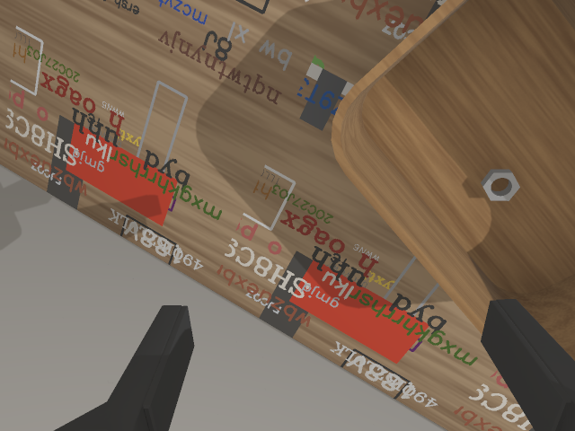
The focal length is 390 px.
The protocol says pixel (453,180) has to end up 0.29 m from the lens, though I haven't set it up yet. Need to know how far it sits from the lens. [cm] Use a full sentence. The camera is separated from pixel (453,180) by 23.1 cm.
